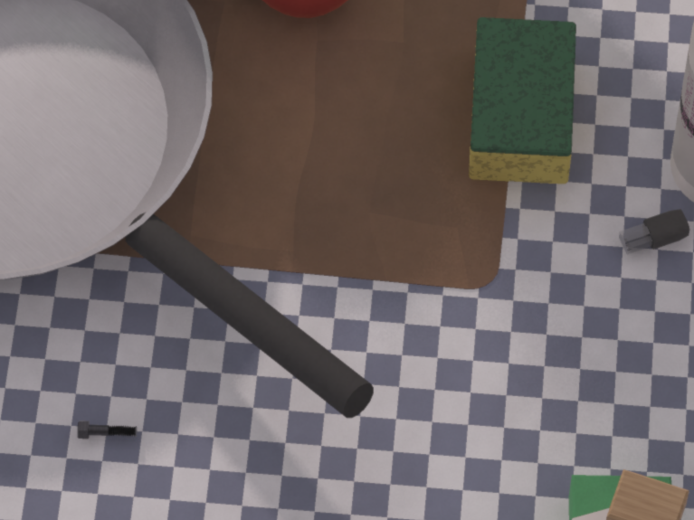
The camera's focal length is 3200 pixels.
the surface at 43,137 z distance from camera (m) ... 1.8
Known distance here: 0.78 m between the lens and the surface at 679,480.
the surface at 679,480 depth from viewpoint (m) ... 0.78
